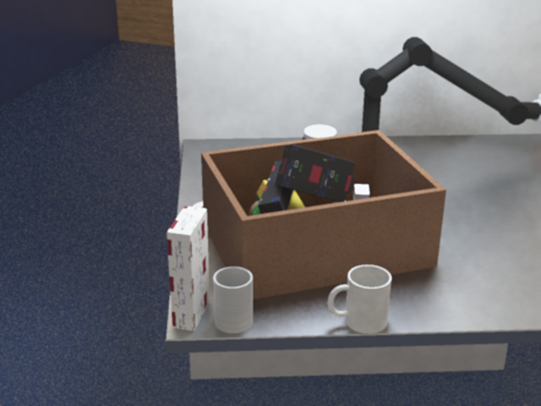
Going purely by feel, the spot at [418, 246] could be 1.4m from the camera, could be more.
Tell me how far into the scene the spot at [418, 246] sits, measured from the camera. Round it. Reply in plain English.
That's 1.6m.
